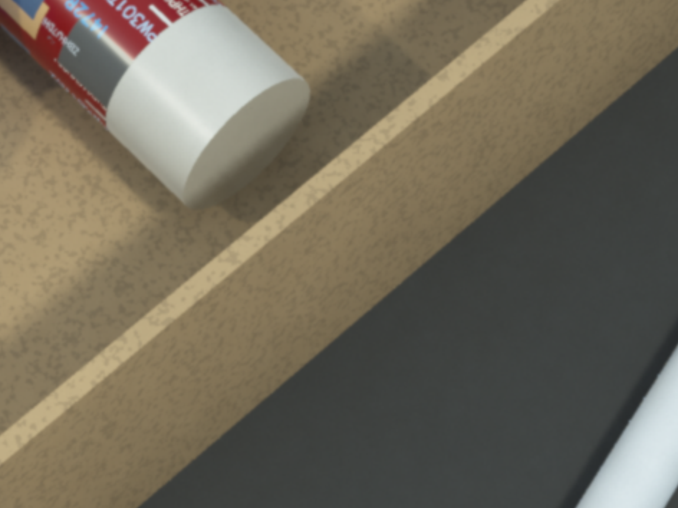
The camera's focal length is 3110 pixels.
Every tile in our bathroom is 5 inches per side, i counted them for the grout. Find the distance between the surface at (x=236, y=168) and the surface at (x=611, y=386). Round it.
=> 6 inches.
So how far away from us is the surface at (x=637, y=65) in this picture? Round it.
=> 44 inches.
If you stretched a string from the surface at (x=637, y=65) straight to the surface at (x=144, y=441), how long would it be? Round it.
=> 9 inches.
